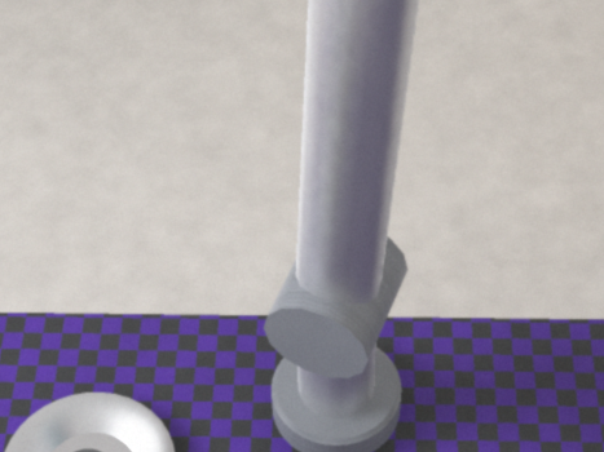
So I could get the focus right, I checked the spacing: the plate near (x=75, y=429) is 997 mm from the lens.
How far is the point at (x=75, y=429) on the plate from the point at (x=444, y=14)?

1470 mm.

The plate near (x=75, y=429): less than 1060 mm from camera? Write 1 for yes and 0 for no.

1

